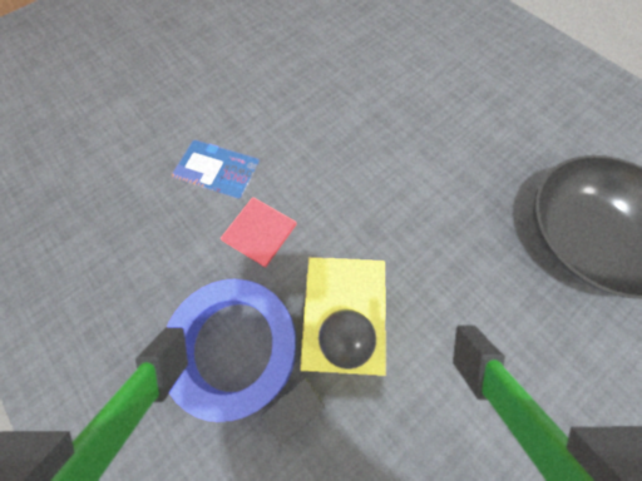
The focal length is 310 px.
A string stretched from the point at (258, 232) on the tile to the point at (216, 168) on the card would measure 10 cm.
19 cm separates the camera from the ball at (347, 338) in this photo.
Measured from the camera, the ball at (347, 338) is 19 cm away.
